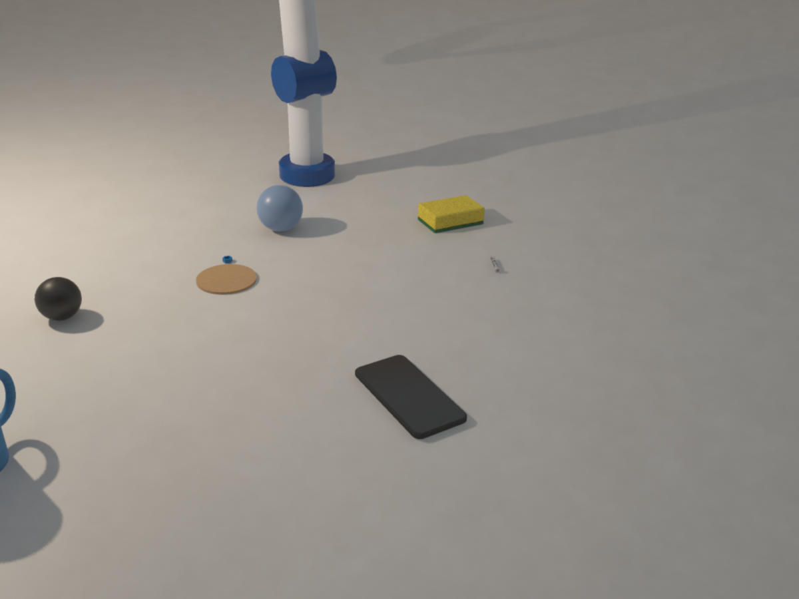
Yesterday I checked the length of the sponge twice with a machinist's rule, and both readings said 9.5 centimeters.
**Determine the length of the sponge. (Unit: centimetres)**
9.5 centimeters

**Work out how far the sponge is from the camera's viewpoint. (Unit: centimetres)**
111.8 centimeters

